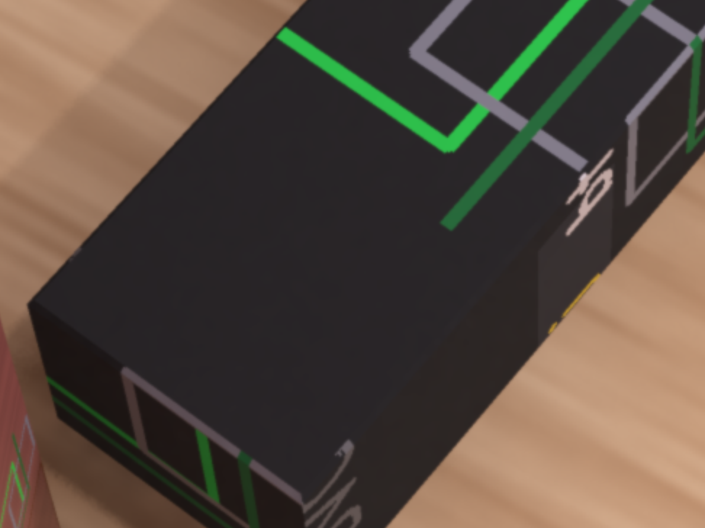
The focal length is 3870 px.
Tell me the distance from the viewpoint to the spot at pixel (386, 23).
approximately 51.6 centimetres
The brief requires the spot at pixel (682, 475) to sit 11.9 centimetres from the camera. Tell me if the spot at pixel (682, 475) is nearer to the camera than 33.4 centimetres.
no
